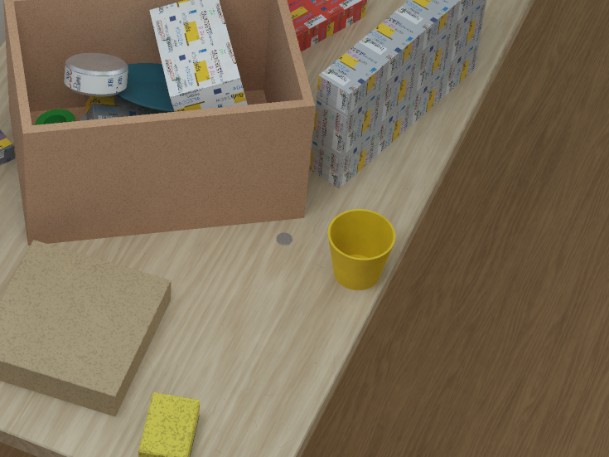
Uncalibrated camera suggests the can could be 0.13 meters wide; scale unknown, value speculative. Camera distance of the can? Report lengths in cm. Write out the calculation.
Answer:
Physical size ≈ 8.3 cm
Endpoints: (65, 74), (127, 74)
Size in pixels = 127 - 65 = 62 px
Focal length ≈ 2220 px
Depth = focal length · physical size / size in pixels = 2220 · 8.3 / 62 = 297.2 cm
